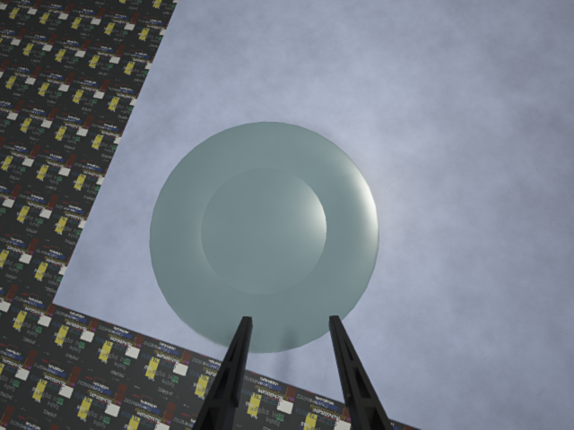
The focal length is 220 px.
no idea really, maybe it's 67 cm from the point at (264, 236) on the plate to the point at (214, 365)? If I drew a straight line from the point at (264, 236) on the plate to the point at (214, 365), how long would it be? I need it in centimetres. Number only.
100.6
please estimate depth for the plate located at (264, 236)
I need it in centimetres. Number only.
25
